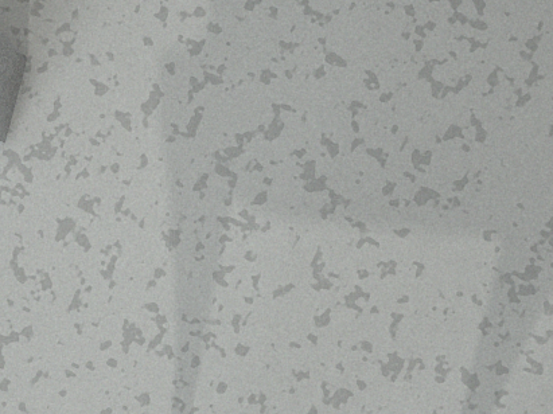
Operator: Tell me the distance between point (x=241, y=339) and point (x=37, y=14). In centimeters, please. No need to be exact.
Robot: About 10 centimeters.
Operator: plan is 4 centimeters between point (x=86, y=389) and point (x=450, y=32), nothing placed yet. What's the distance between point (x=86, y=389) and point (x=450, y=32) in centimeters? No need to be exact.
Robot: They're about 12 centimeters apart.
